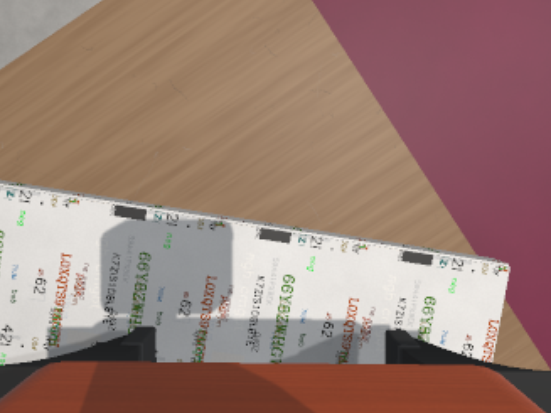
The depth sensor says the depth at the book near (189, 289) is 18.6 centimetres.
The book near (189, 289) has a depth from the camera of 18.6 centimetres.
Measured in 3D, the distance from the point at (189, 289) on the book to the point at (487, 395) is 13.3 centimetres.
